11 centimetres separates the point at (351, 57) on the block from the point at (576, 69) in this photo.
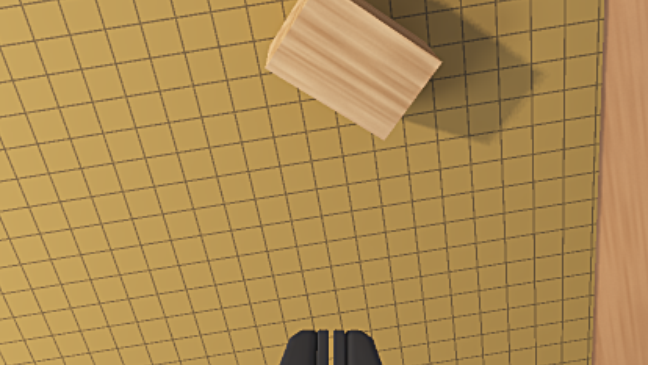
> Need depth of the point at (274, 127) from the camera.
26.8 centimetres
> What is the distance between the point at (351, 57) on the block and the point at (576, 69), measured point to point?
11 centimetres
